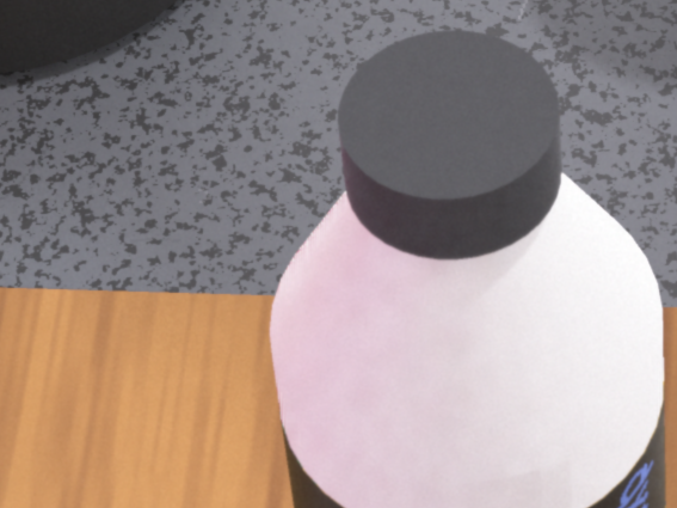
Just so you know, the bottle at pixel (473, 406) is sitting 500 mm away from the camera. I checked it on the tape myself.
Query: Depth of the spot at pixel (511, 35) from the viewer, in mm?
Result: 683
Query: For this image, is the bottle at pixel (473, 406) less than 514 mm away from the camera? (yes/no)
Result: Yes.
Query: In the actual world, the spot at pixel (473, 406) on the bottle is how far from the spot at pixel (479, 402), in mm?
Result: 1
